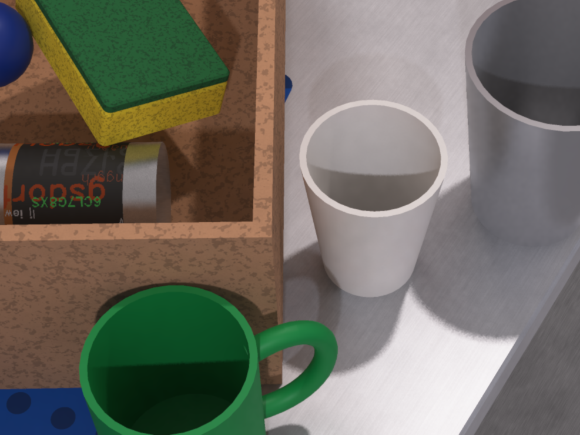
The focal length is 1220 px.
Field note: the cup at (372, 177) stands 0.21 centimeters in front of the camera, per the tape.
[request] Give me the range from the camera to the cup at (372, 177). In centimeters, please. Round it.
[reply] It looks closer to 59 centimeters, so I'd double-check that 0.21 centimeters.
